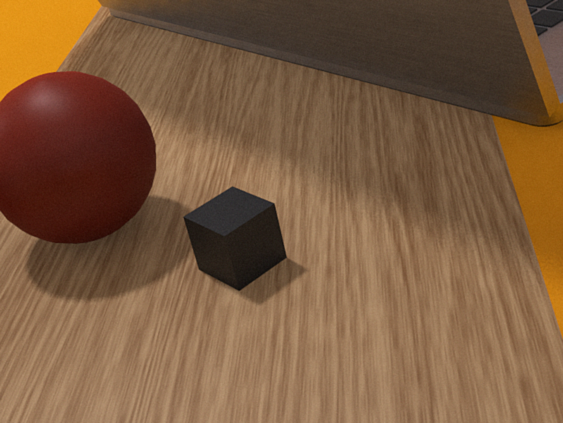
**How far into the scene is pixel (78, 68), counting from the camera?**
Estimated at 525 millimeters.

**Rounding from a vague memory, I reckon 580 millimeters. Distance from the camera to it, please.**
Its depth is about 525 millimeters.

